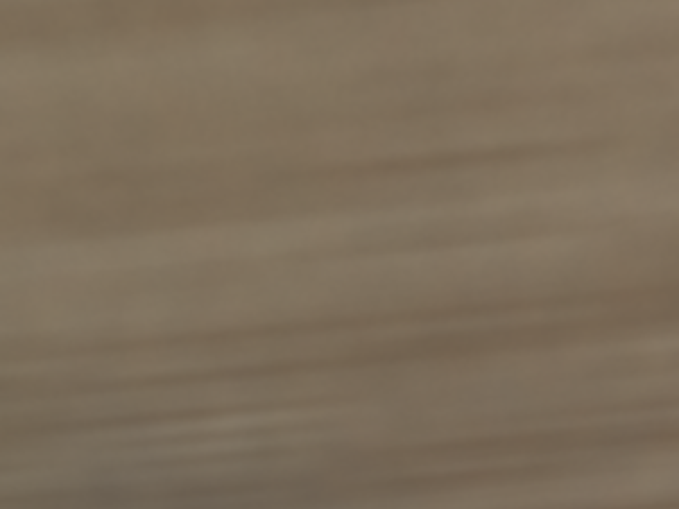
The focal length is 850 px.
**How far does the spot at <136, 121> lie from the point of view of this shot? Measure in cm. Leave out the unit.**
8.1

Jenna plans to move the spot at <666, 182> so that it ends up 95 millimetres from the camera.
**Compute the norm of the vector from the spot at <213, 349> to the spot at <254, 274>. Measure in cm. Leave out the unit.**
1.1

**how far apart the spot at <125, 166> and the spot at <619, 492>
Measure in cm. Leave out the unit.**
7.7

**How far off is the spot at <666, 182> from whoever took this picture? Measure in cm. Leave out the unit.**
9

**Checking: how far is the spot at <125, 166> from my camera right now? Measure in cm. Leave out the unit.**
8.3

